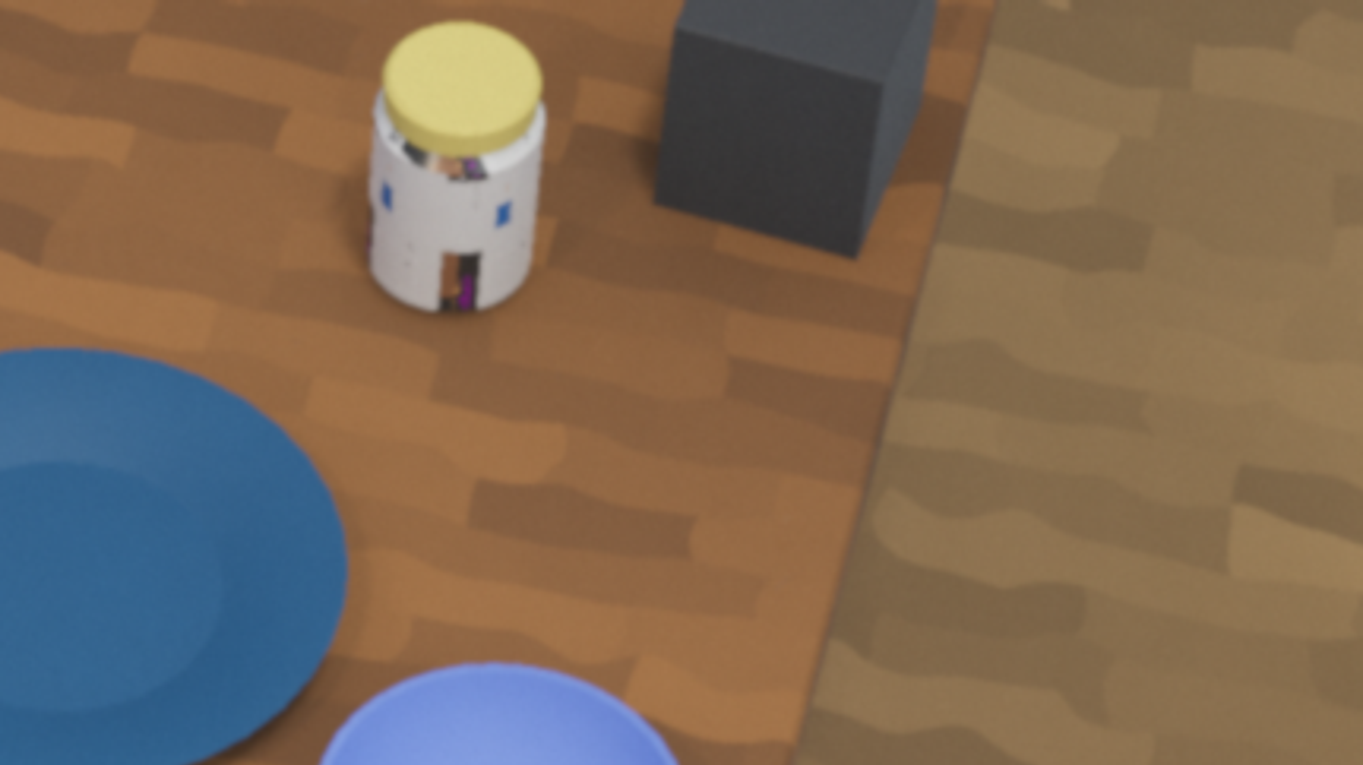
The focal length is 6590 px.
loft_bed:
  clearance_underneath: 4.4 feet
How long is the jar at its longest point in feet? close to 0.3 feet
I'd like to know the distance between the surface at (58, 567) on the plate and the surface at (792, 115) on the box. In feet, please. The distance is about 1 foot.
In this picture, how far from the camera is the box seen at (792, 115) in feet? It's about 7.8 feet away.
